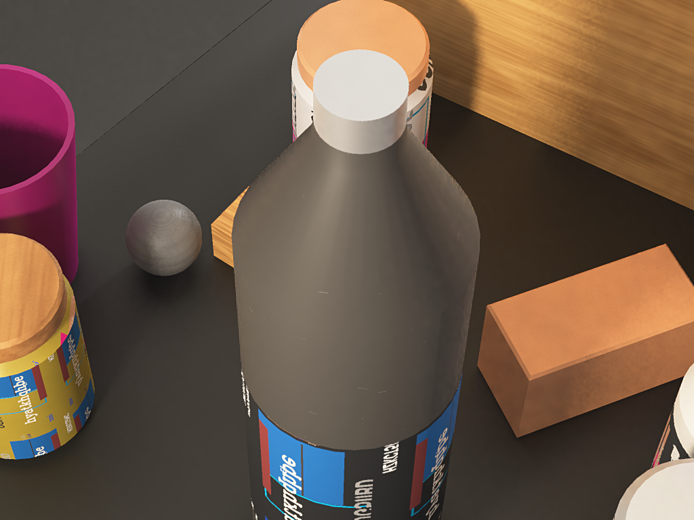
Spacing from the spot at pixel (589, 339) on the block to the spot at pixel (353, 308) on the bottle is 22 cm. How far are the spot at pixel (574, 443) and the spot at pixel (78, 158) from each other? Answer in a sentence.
The distance from the spot at pixel (574, 443) to the spot at pixel (78, 158) is 28.6 cm.
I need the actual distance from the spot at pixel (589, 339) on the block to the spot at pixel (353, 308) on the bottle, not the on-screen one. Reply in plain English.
Straight-line distance, the spot at pixel (589, 339) on the block to the spot at pixel (353, 308) on the bottle: 22 cm.
